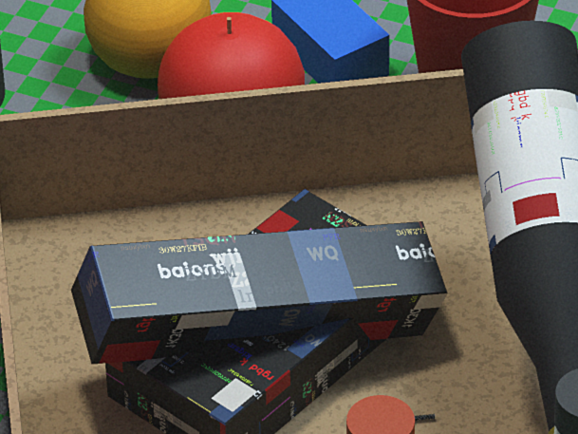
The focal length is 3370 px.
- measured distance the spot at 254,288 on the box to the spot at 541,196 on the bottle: 0.15 metres
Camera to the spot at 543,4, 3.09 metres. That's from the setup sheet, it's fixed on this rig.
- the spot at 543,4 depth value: 3.09 metres
